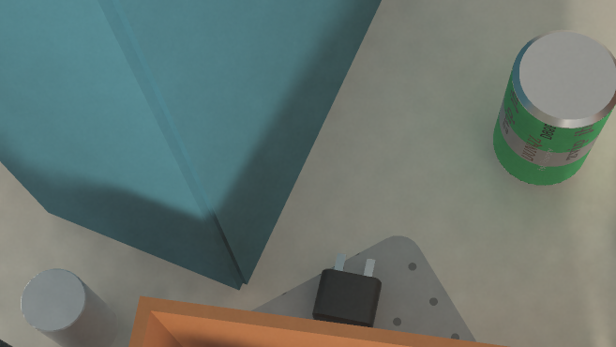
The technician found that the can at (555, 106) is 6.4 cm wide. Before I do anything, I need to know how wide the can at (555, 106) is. 6.4 cm.
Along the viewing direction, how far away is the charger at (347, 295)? 61 cm.
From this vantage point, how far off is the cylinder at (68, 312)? 55.1 cm.
